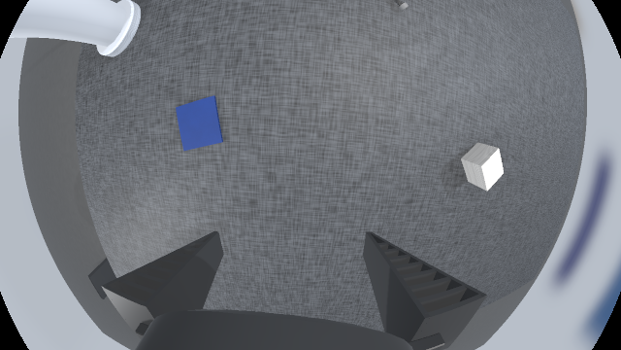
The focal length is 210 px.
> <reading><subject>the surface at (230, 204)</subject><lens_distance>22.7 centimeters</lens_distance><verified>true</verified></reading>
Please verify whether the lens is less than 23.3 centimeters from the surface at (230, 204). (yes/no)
yes
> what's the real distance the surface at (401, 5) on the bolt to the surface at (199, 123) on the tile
26.1 centimeters
